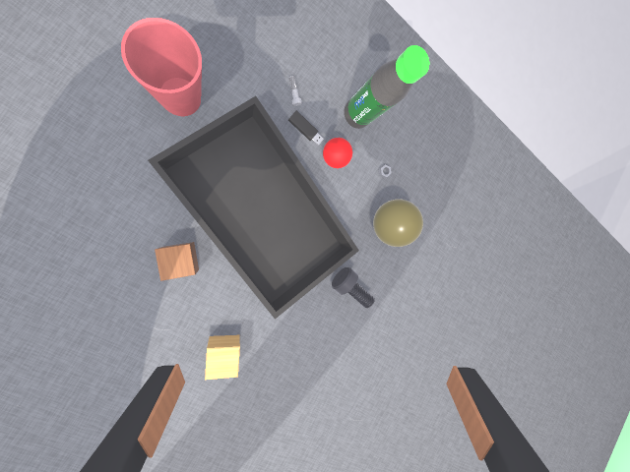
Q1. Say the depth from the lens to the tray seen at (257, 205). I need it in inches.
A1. 14 inches.

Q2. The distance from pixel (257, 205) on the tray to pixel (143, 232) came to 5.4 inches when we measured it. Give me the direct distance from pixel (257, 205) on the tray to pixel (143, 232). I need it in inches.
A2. 5.4 inches.

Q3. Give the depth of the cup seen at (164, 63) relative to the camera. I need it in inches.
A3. 11.6 inches.

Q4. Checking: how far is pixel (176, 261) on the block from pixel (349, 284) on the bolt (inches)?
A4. 8.3 inches.

